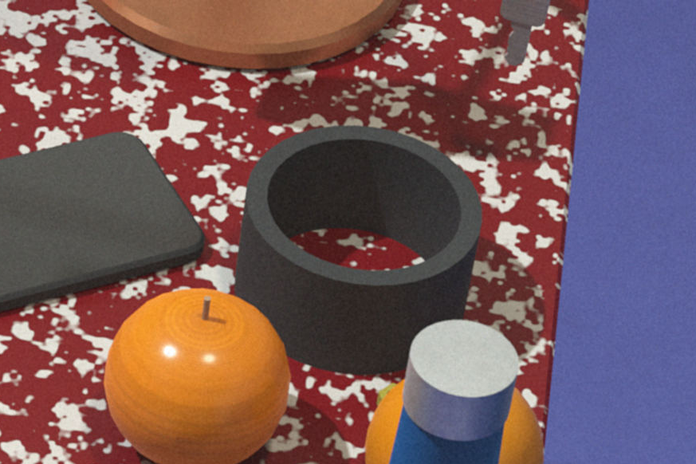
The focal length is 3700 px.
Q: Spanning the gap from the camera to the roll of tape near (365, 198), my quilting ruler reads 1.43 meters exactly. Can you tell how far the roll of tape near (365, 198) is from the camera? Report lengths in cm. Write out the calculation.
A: Distance from the camera = 143.0 cm (given)
There's nothing to calculate: the depth is 143.0 cm.
